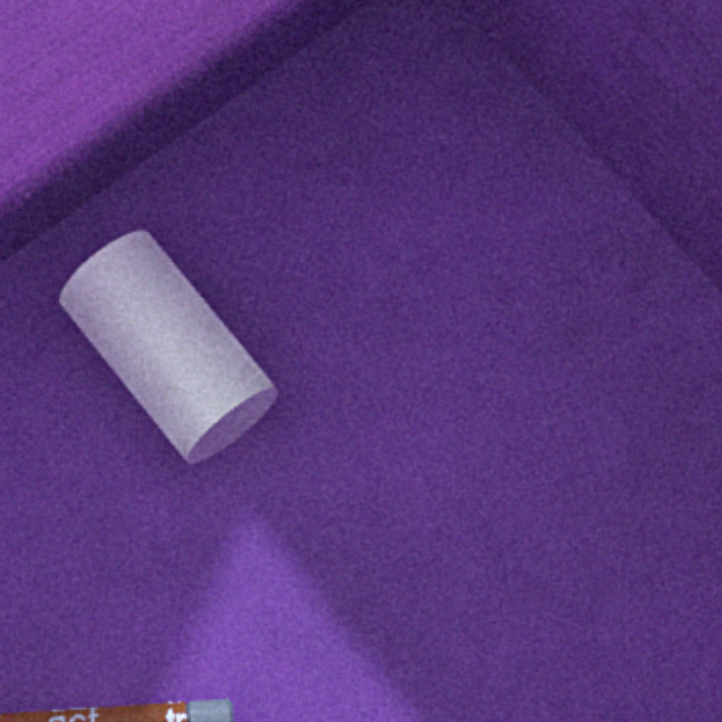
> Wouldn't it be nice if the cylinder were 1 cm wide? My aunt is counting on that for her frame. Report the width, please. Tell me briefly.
It measures about 2.8 cm.
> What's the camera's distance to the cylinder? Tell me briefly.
The cylinder sits about 56.4 cm away.
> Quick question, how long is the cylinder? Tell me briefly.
close to 5.9 cm
